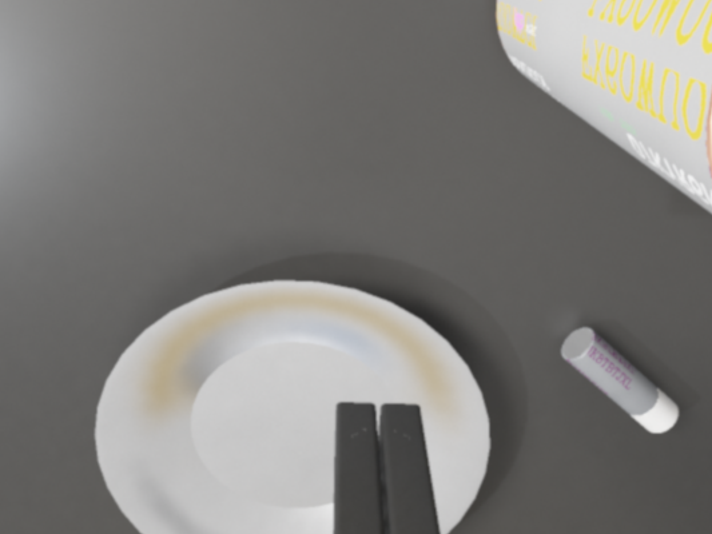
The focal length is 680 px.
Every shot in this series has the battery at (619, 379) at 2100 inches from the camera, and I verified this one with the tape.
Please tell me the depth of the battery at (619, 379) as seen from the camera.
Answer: It looks closer to 9.8 inches, so I'd double-check that 2100 inches.
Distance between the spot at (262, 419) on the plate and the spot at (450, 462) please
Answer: Roughly 2.9 inches in a straight line.
